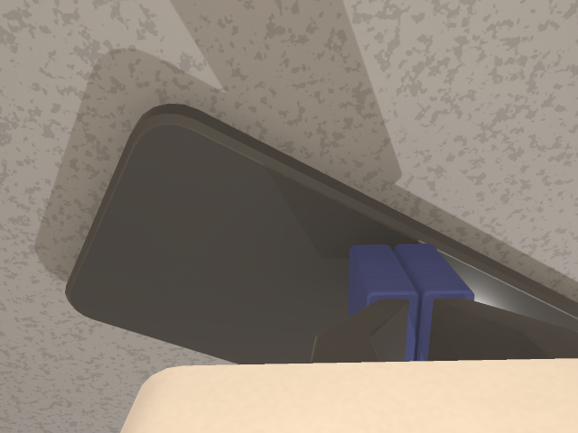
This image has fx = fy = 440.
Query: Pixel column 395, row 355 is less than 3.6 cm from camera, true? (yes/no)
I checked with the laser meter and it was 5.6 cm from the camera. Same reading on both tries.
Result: no
